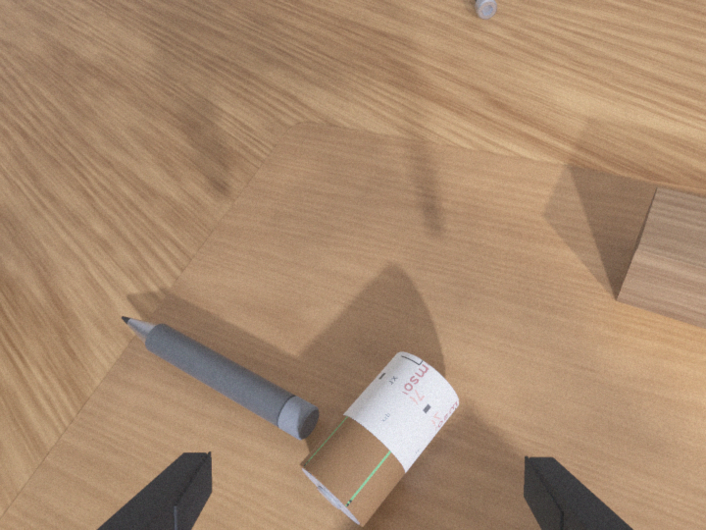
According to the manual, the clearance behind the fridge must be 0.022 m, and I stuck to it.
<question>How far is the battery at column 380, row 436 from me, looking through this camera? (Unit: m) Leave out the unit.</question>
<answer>0.205</answer>
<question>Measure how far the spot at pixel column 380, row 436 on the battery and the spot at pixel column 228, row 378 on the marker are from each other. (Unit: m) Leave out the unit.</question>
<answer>0.081</answer>
